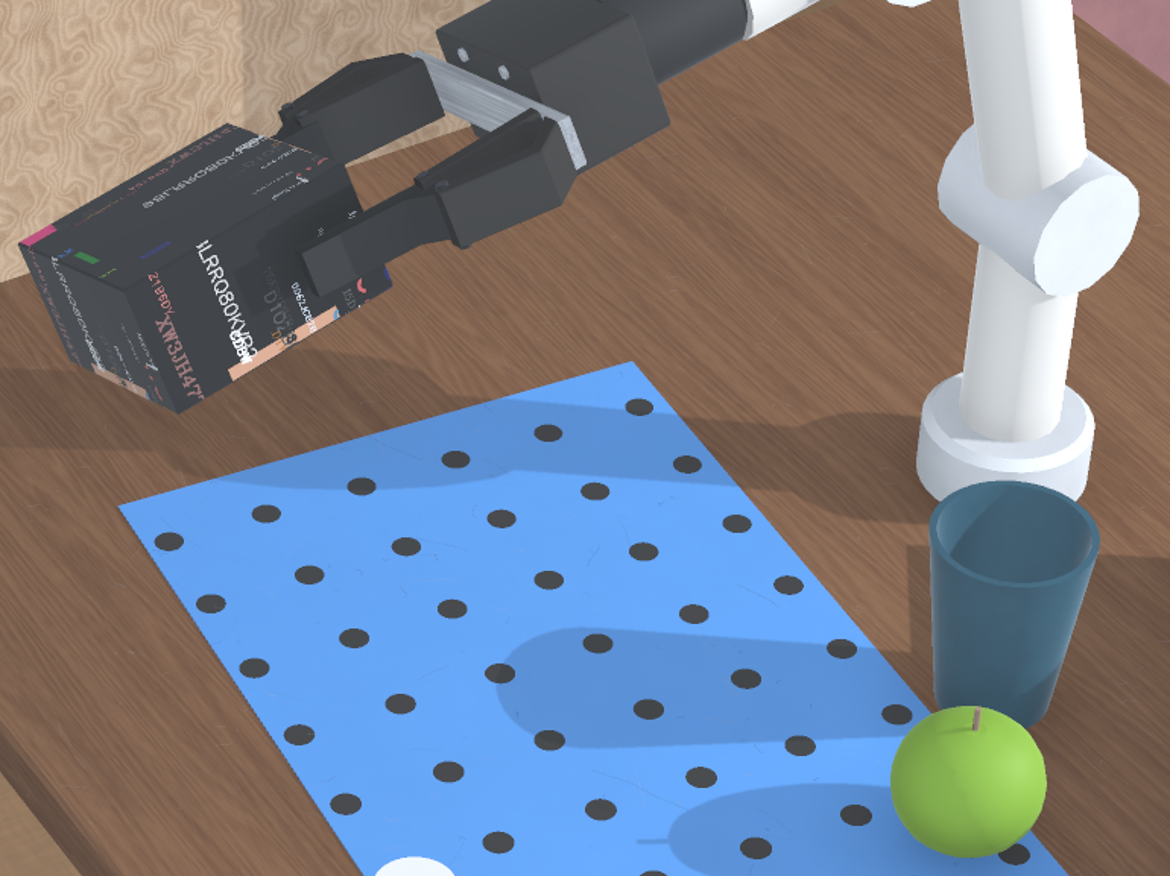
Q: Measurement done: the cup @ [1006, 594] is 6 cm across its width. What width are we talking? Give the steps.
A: Real size ≈ 6.0 cm (from the question)
No estimate is needed, so the answer is 6.0 cm.
